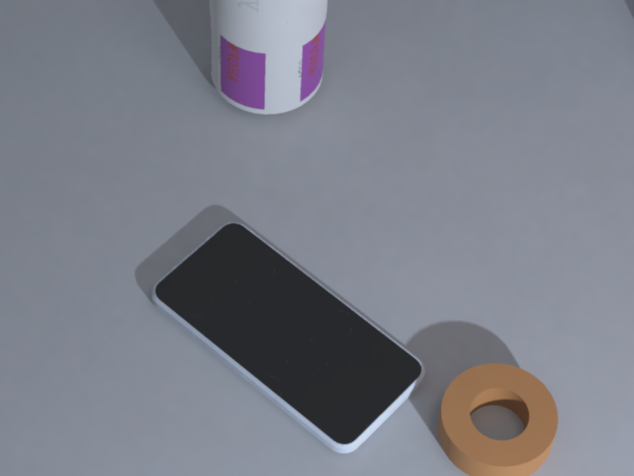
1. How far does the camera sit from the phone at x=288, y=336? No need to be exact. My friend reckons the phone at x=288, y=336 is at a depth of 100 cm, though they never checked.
approximately 98 cm
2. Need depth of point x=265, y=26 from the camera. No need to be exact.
approximately 100 cm
